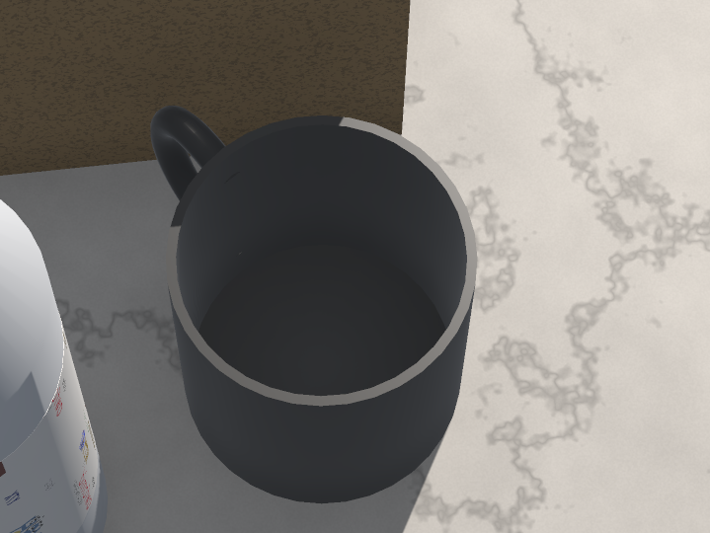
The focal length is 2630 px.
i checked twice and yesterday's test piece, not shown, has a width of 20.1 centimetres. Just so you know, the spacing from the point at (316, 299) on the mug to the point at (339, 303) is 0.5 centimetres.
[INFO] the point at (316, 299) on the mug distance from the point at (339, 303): 0.5 centimetres
